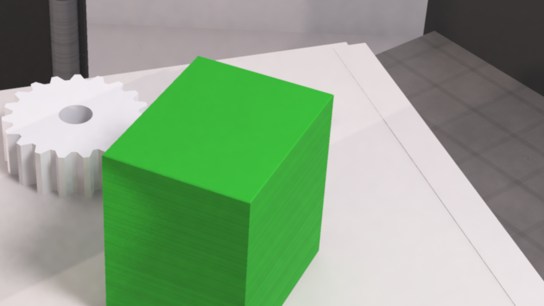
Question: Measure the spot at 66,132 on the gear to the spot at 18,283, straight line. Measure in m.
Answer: Around 0.067 m.

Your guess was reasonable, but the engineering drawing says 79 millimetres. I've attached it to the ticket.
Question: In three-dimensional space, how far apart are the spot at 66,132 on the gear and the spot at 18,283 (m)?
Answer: The stated value is 0.079 m.

